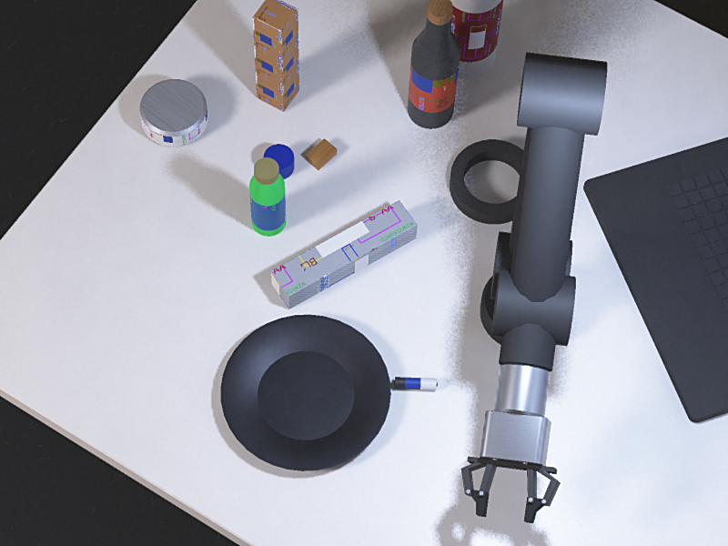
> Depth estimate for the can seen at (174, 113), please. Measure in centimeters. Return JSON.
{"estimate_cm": 250}
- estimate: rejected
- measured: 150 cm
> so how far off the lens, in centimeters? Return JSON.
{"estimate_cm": 150}
